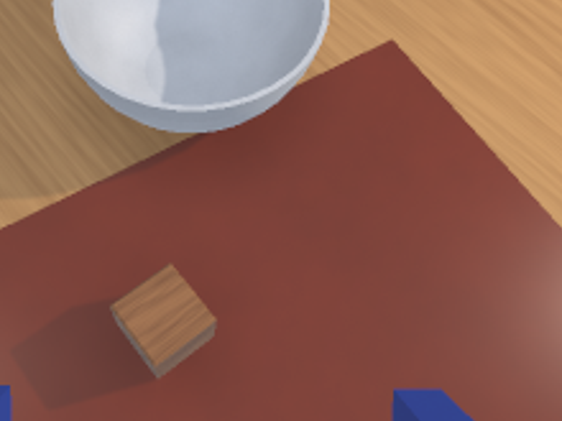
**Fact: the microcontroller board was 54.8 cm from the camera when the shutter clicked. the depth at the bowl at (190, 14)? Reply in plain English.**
Approximately 36.6 cm.

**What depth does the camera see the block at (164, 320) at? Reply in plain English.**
It's 25.2 cm away.

